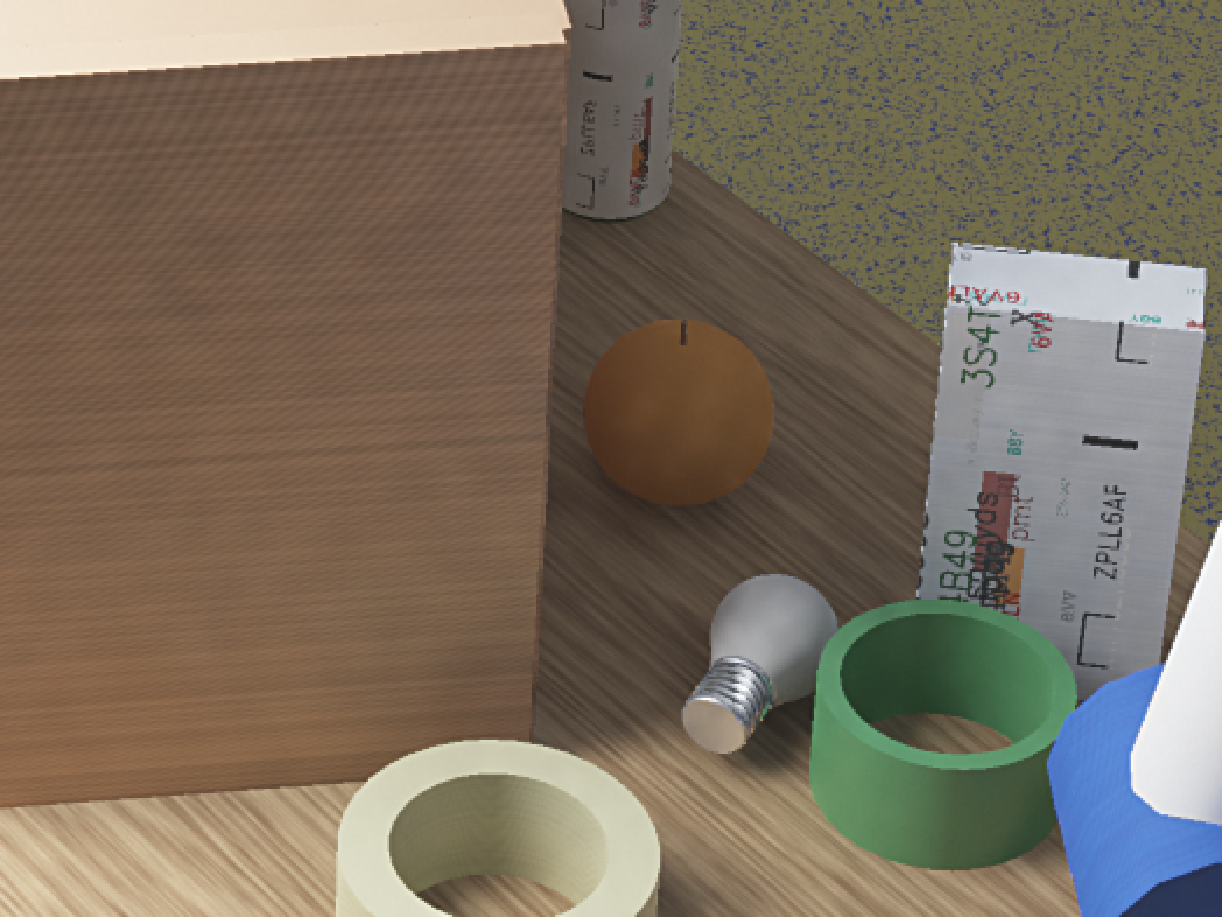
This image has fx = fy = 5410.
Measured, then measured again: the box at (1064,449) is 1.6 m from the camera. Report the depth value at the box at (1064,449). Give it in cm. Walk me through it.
Distance from the camera: about 160.0 cm (your figure)
So the depth is 160.0 cm.
